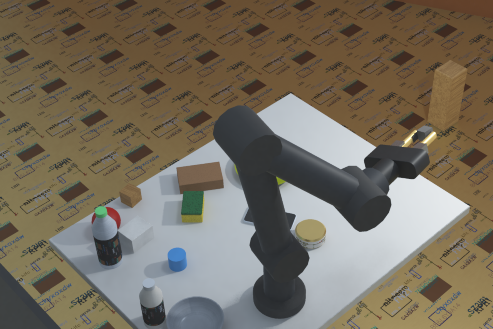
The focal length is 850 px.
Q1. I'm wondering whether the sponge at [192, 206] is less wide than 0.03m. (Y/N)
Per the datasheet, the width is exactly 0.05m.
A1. N

